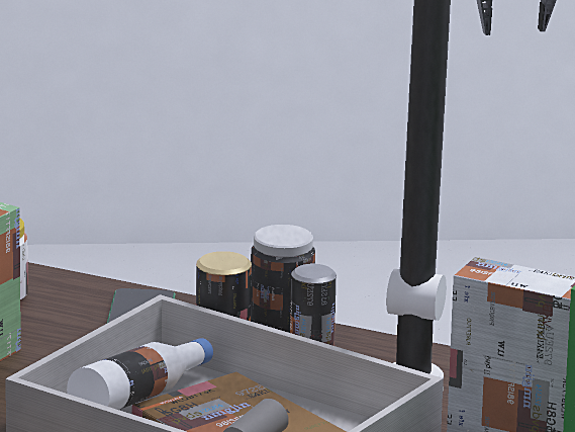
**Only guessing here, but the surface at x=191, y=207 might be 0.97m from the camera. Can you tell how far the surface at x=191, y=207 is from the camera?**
6.85m

